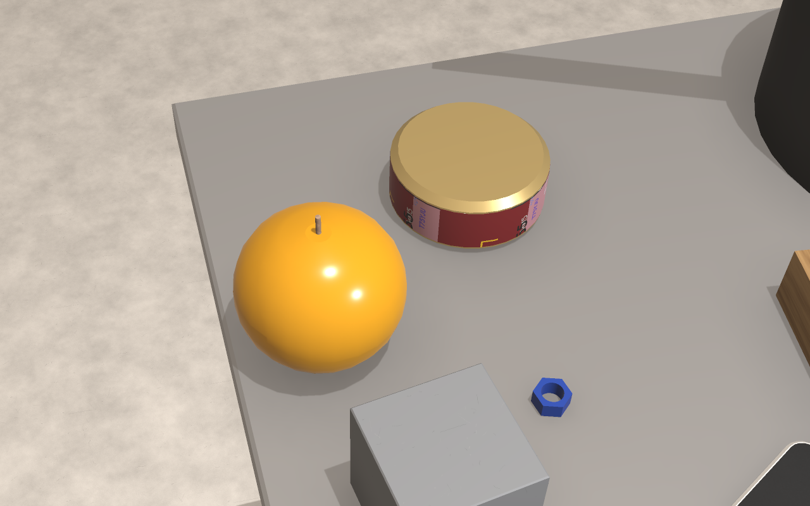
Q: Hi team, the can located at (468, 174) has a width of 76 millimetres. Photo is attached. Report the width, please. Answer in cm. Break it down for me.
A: Real size = 7.6 cm (your figure)
No estimate is needed, so the answer is 7.6 cm.
